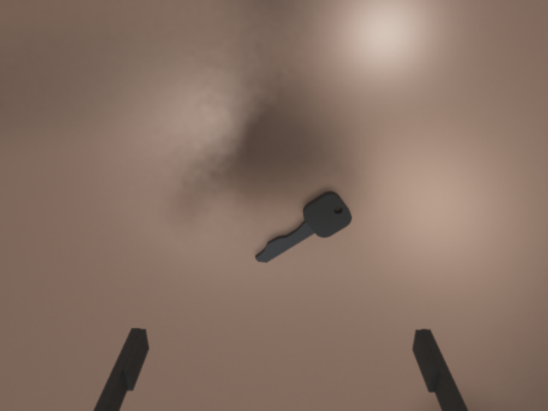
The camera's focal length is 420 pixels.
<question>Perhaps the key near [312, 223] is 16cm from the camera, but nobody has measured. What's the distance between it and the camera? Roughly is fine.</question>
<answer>It's about 20cm away.</answer>
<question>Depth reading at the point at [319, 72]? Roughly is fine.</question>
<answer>I'd estimate 17cm.</answer>
